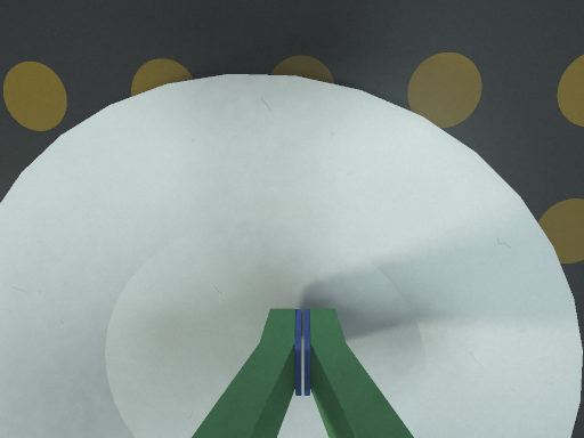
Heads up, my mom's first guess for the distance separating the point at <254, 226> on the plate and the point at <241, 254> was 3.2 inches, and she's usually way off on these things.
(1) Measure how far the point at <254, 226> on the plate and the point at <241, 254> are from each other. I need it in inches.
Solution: 0.5 inches
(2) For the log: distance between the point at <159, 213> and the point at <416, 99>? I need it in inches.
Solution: 3.9 inches
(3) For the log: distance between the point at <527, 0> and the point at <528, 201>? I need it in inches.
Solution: 2.6 inches
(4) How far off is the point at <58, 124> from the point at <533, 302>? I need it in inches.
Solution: 7.1 inches
